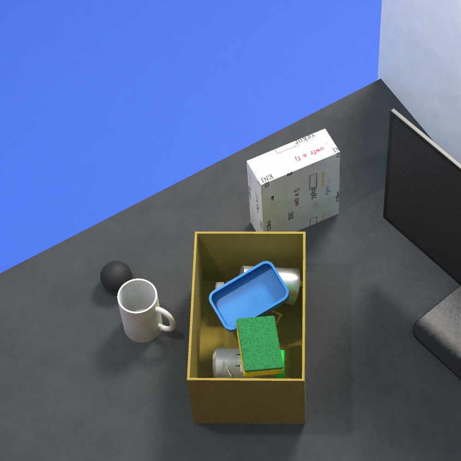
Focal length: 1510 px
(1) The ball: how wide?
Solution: 0.06 metres
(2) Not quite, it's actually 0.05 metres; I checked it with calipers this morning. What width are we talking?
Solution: 0.05 metres
